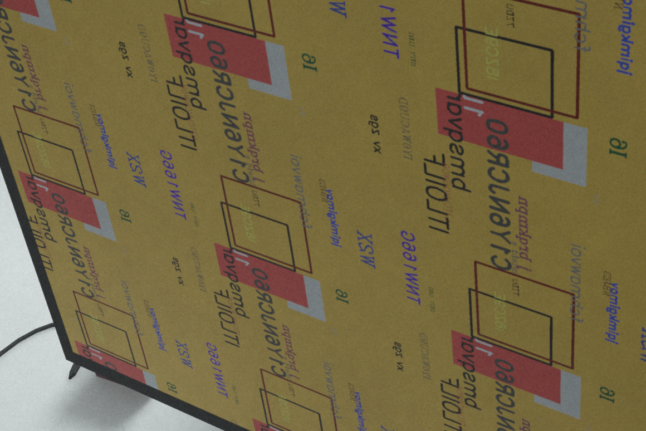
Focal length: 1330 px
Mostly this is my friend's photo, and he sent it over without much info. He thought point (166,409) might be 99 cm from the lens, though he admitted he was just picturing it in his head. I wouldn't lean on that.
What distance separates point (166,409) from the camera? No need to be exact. 87 cm
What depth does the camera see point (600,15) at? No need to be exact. 39 cm
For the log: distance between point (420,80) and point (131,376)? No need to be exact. 31 cm
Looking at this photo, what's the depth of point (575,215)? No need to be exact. 45 cm
